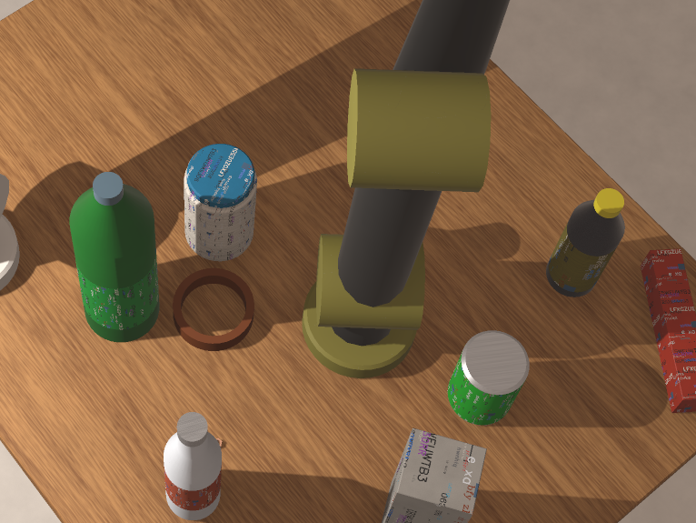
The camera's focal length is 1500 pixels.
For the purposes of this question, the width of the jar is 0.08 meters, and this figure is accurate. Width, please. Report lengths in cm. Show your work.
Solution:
Actual span: about 8.0 cm (as stated)
No estimate is needed, so the answer is 8.0 cm.
